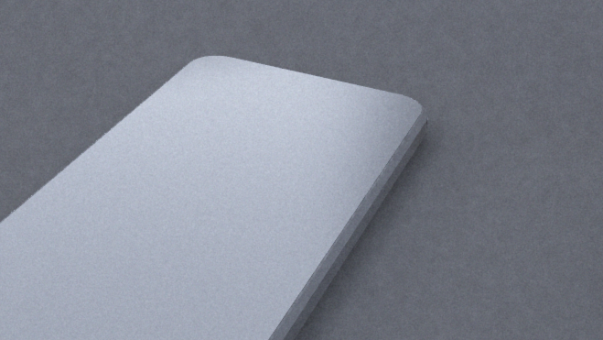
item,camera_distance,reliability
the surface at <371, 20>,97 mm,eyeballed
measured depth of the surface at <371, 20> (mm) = 375
